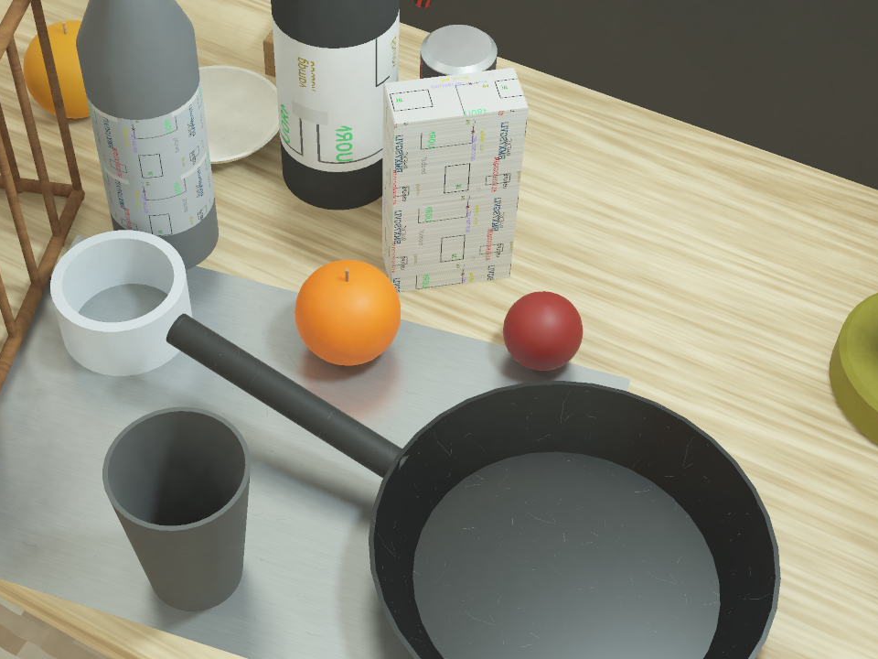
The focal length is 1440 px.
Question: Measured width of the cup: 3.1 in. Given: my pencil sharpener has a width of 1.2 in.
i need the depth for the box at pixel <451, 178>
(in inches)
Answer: 37.6

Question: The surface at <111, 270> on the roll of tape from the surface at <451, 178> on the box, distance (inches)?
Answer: 10.1

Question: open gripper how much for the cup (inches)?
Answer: 3.1

